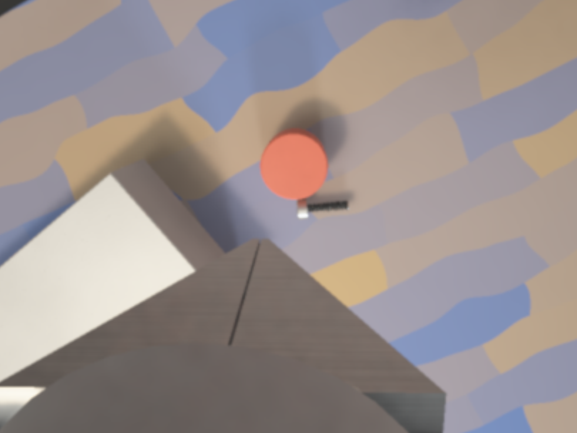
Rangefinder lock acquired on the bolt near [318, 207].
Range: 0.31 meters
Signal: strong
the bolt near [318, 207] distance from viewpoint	0.31 meters
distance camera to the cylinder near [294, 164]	0.28 meters
